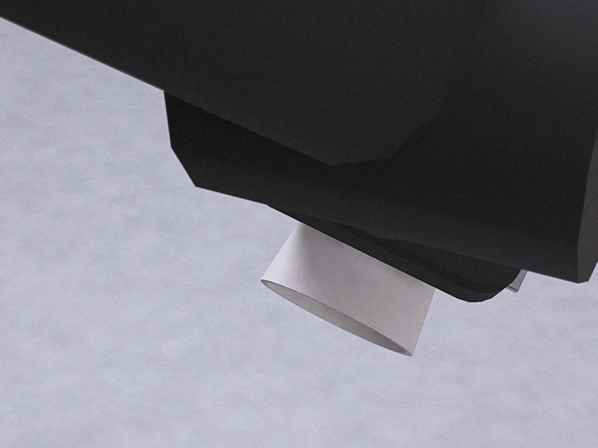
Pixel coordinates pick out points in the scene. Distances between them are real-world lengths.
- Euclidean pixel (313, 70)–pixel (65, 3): 0.052 metres.
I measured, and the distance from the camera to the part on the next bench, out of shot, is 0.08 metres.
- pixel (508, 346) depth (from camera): 1.876 metres.
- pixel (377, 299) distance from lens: 0.475 metres.
